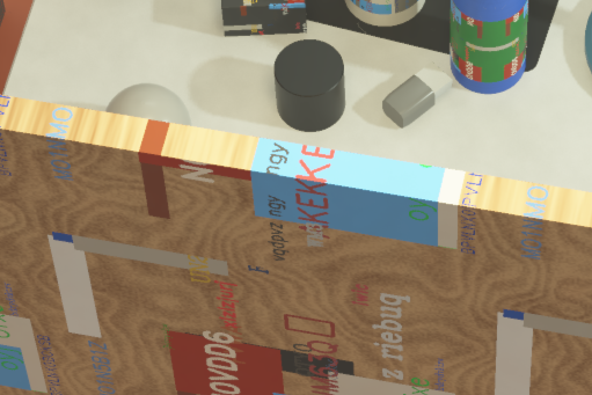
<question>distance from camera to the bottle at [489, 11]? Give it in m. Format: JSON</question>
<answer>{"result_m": 2.02}</answer>
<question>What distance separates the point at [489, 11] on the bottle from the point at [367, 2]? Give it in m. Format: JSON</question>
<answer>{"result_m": 0.13}</answer>
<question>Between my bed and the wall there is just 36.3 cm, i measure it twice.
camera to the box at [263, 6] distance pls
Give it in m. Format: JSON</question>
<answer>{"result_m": 2.11}</answer>
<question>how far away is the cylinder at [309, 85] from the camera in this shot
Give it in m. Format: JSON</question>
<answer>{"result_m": 2.06}</answer>
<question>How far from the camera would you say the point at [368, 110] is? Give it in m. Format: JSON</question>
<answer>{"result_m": 2.1}</answer>
